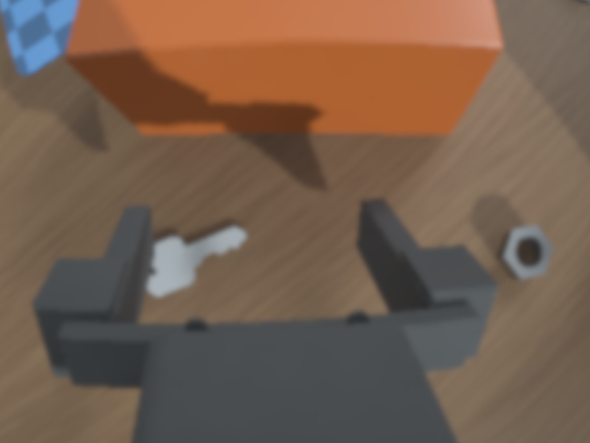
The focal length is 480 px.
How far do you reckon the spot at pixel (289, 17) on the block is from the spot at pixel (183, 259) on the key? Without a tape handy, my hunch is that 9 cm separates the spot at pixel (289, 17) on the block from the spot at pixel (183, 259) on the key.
Estimated: 10.6 cm.
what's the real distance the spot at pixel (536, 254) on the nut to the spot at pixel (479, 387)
Approximately 5.7 cm.
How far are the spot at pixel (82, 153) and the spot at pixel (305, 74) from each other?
Looks like 11.9 cm.
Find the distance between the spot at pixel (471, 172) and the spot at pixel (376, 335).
Roughly 12.2 cm in a straight line.
